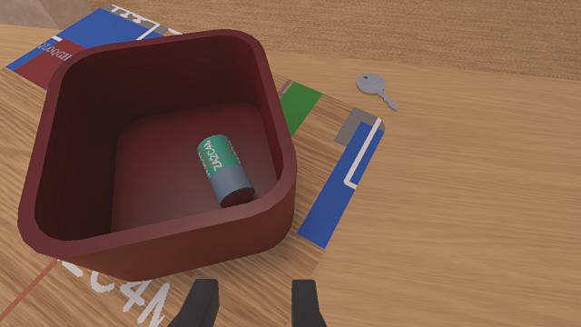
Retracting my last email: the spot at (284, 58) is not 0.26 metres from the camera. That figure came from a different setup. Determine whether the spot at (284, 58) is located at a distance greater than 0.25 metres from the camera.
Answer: yes
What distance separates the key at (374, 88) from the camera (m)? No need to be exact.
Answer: 0.28
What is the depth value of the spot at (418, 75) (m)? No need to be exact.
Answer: 0.29
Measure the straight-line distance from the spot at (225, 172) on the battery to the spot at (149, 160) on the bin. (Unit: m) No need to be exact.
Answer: 0.08
